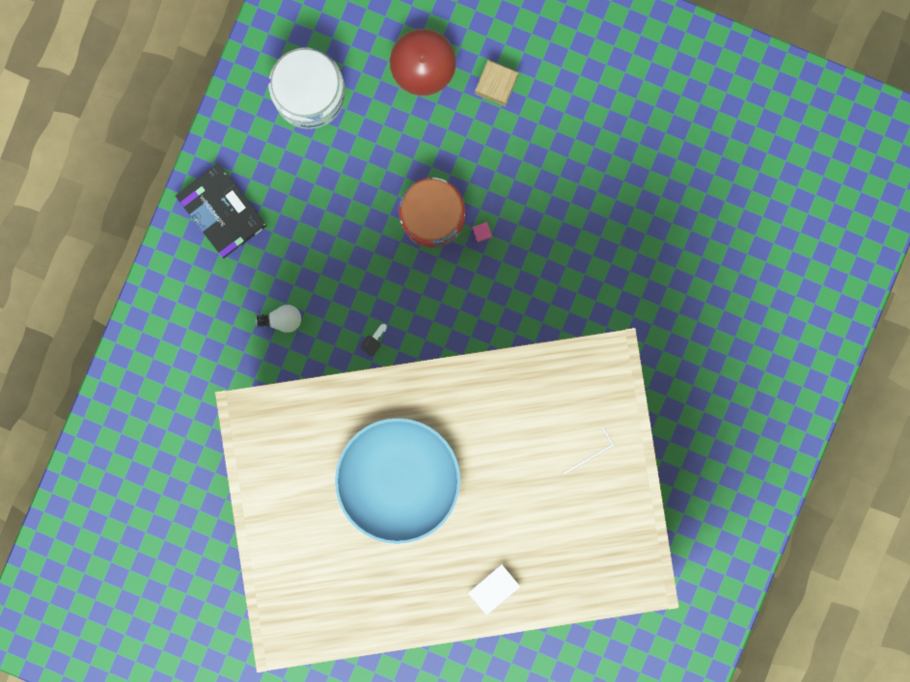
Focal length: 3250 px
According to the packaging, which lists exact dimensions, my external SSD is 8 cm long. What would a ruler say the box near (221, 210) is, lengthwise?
9 cm
